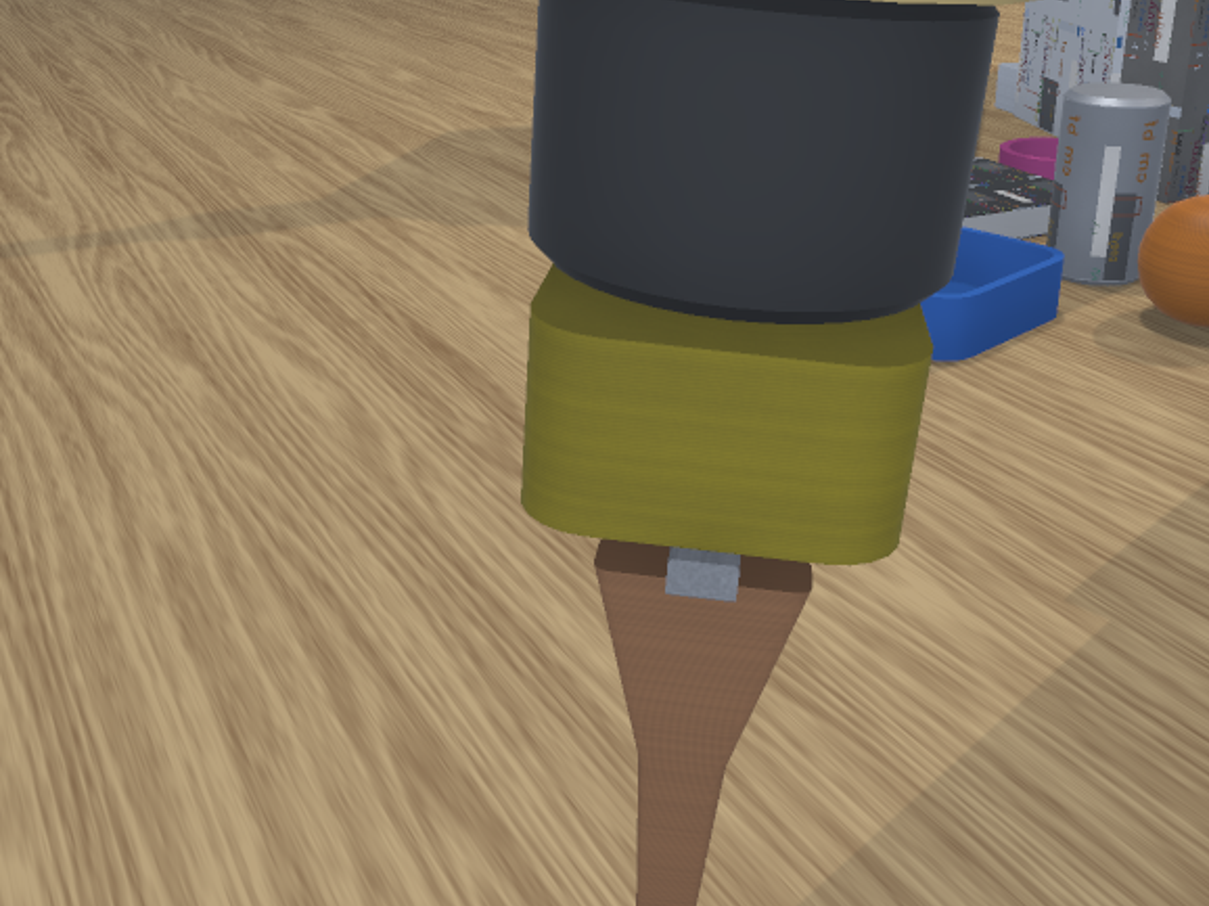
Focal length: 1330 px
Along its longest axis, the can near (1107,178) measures 128 mm.
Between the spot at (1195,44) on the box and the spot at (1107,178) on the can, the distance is 249 mm.
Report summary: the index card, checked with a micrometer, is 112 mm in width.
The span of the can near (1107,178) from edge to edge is 64 mm.
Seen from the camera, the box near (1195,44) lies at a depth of 1019 mm.
